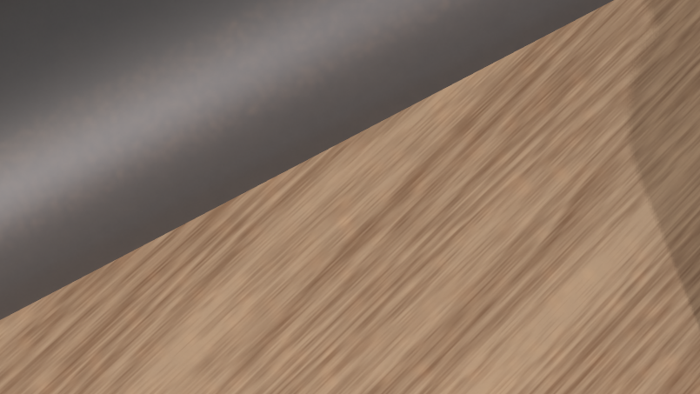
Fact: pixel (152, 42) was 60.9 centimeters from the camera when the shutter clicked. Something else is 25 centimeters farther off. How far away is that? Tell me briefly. That comes to 85.9 centimeters.
